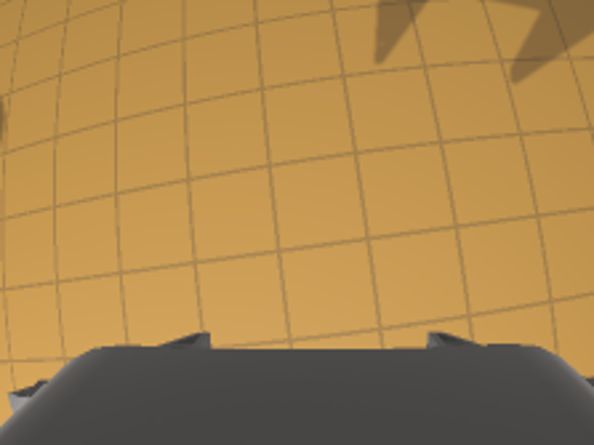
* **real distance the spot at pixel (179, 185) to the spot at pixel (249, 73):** 0.063 m
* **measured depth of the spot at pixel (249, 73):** 0.219 m
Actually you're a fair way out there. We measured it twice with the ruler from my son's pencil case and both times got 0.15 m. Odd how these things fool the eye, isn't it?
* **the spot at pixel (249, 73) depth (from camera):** 0.15 m
